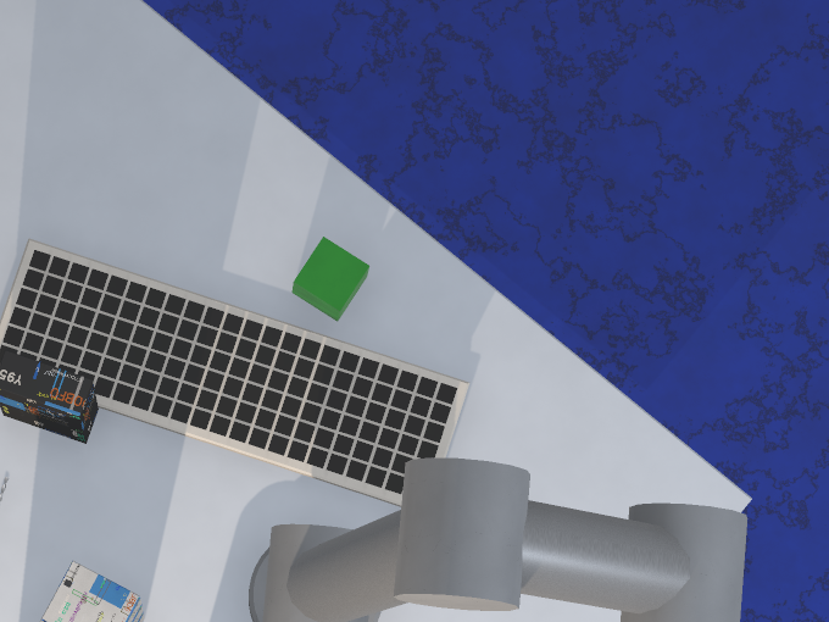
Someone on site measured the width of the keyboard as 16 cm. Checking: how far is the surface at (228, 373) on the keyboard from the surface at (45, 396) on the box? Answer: 28 cm.
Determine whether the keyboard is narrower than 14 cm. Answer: Nope.
